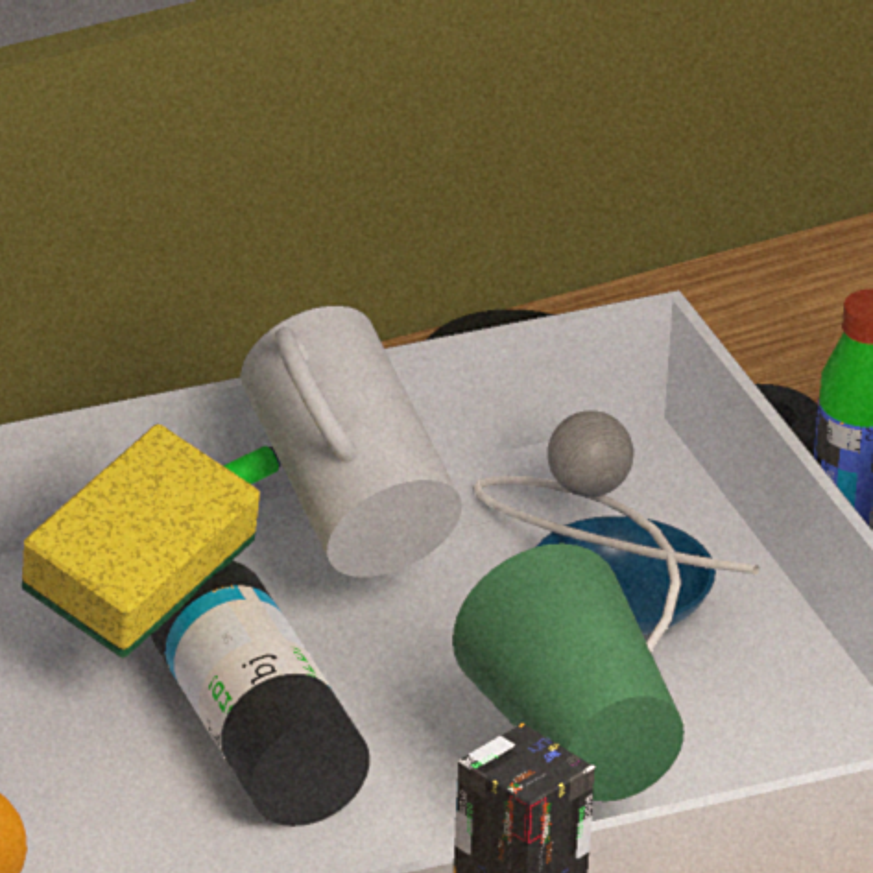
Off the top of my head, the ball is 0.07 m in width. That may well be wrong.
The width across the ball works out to 0.04 m.
